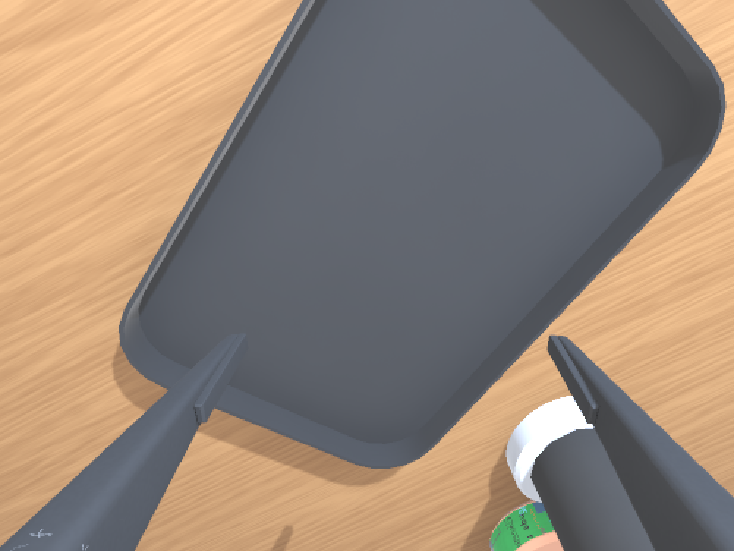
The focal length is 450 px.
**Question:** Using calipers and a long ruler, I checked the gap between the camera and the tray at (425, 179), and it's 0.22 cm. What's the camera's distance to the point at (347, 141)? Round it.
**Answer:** 0.21 metres

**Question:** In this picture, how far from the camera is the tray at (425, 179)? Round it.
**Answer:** It looks closer to 0.22 metres, so I'd double-check that 0.22 cm.

